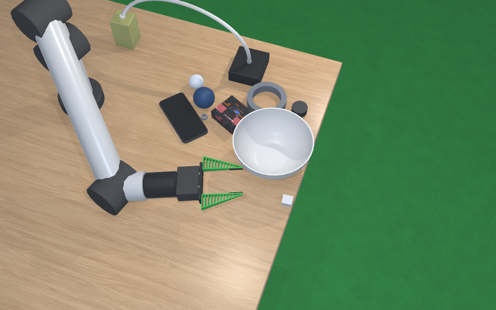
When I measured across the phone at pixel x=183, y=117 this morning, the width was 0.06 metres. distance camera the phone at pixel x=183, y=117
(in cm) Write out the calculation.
Real size = 6.0 cm (given)
Endpoints: (171, 124), (194, 110)
Size in pixels = √((194 − 171)² + (124 − 110)²) = 27 px
Focal length ≈ 550 px
Distance from the camera = focal length × real size / size in pixels = 550 × 6.0 / 27 = 122.2 cm
